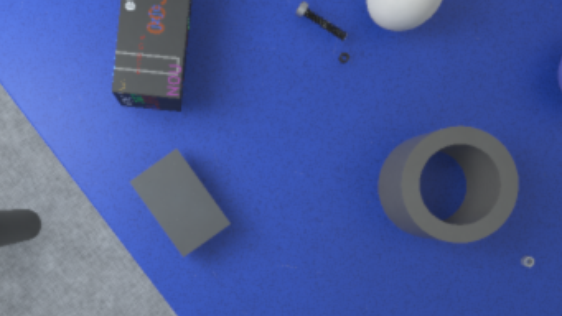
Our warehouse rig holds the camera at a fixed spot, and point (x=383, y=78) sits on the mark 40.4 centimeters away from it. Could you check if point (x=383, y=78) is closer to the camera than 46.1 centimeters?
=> Yes
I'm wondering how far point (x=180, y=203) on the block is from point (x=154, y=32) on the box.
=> 13.2 centimeters
